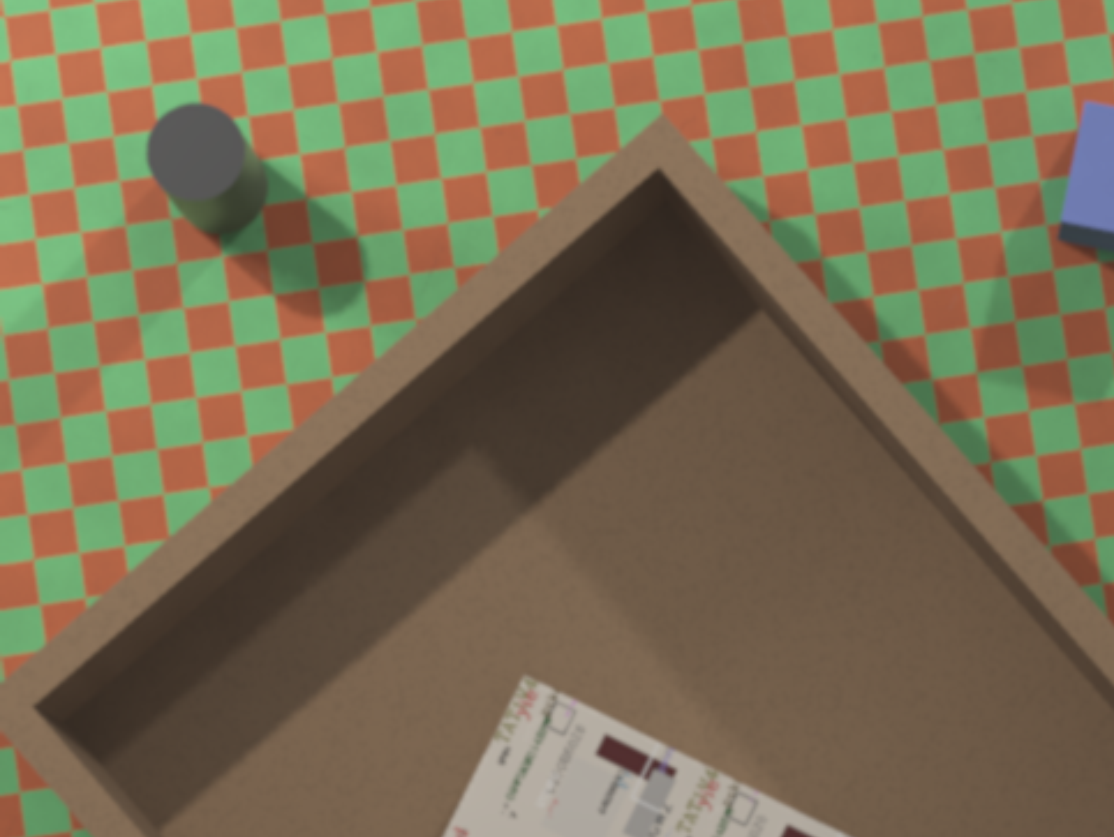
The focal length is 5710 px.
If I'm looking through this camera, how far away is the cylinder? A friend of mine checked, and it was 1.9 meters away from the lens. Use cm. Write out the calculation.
Depth ≈ 190.0 cm (from the question)
So the depth is 190.0 cm.
